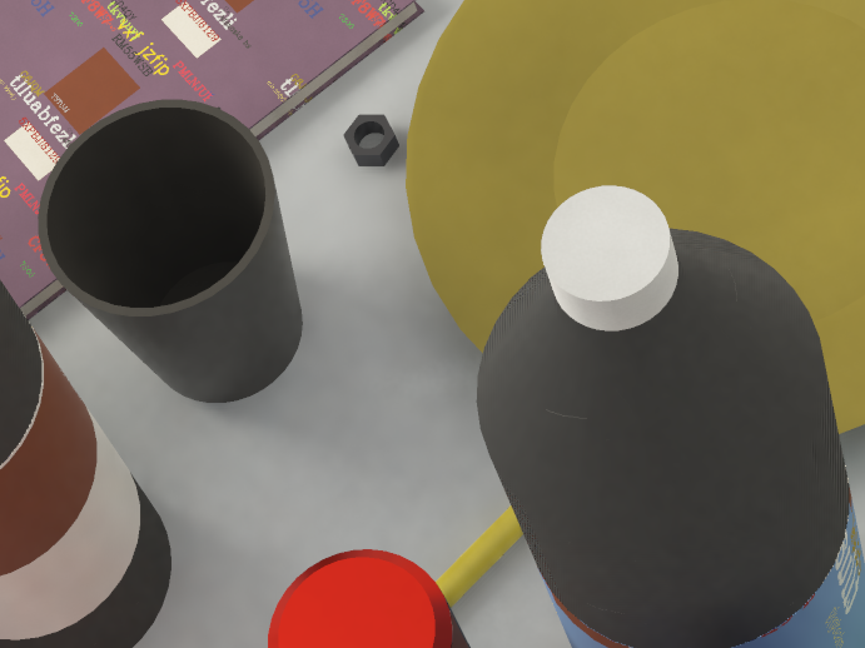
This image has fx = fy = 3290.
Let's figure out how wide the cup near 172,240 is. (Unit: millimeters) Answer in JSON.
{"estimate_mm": 74}
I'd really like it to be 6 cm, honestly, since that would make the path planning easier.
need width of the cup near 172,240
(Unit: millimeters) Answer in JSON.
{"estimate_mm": 74}
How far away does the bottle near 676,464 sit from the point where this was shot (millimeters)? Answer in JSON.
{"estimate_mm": 793}
